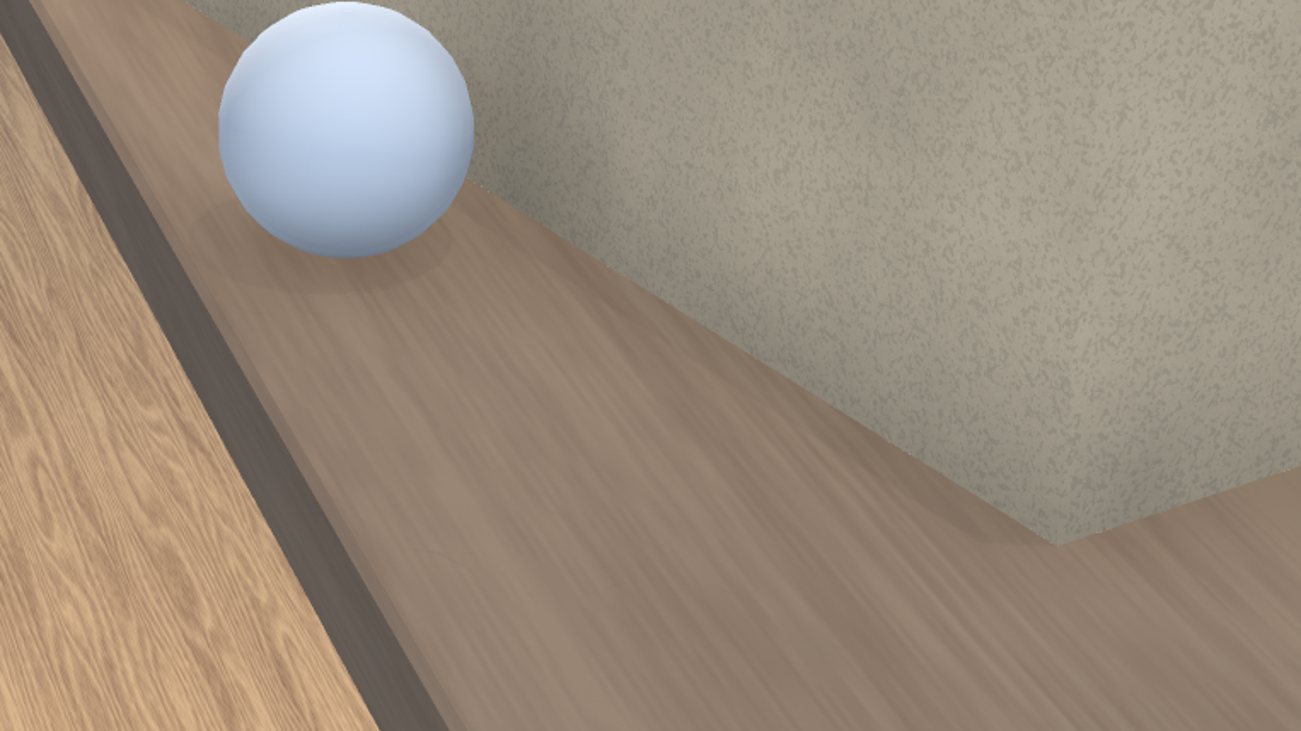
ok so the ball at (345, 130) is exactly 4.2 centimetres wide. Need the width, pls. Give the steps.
Real span = 4.2 cm, as given
No estimate is needed, so the answer is 4.2 cm.
